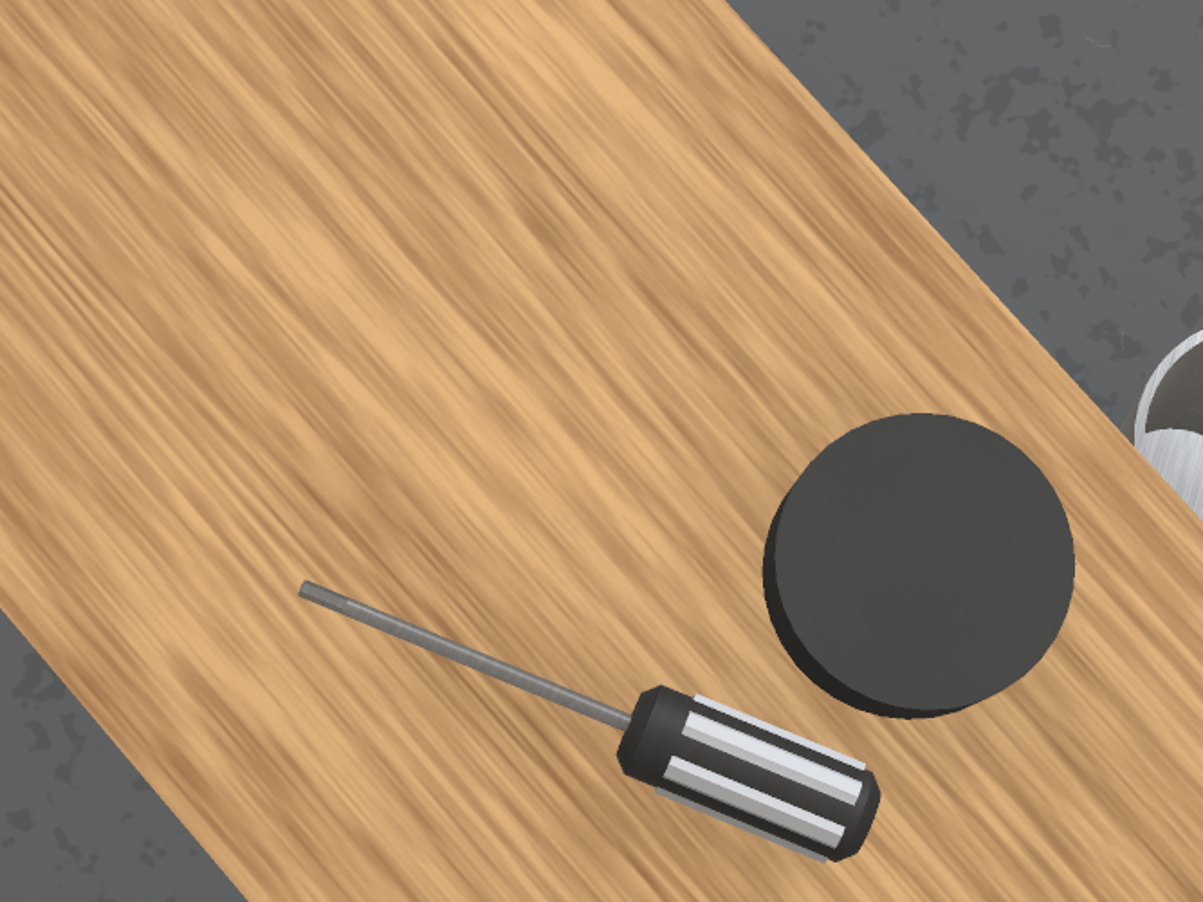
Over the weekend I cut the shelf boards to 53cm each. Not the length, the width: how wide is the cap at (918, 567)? Approximately 6.2cm.
